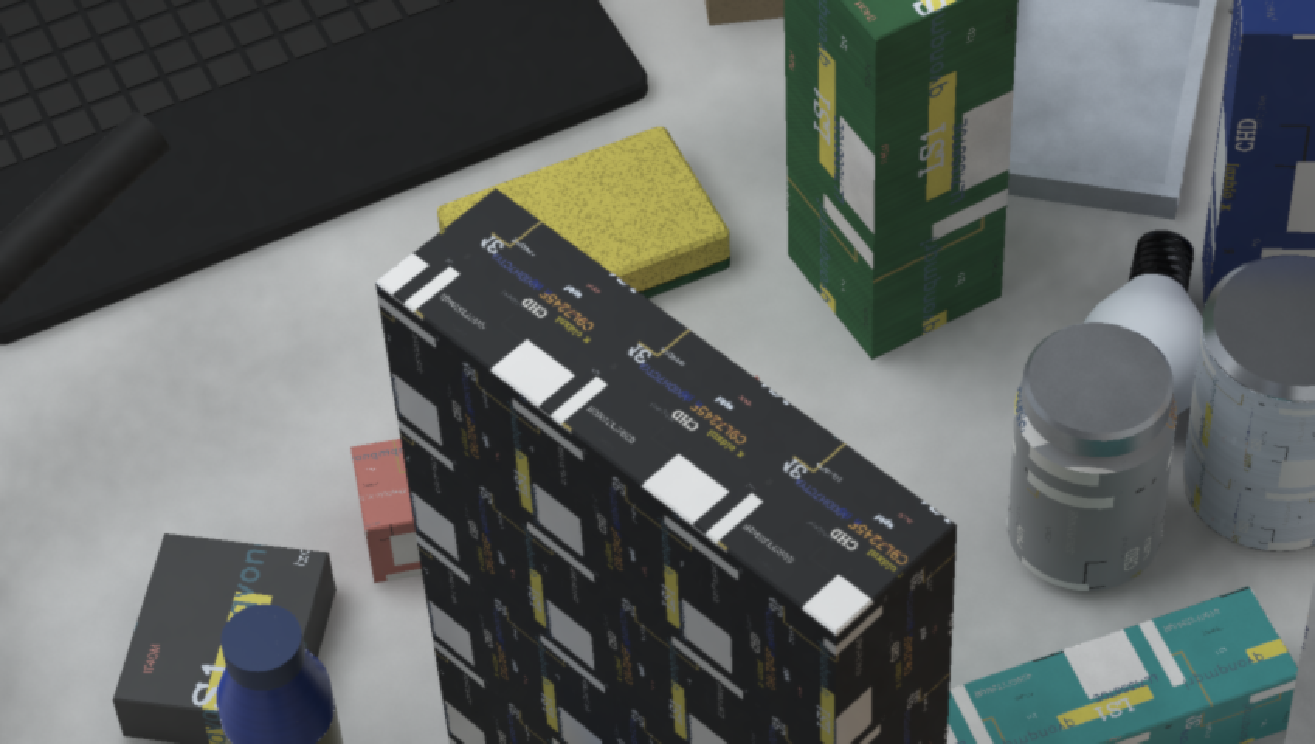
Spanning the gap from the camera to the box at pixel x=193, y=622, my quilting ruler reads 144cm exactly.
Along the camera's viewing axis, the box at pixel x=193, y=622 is 144cm out.
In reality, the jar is 6cm wide.
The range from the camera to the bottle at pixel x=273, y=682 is 132cm.
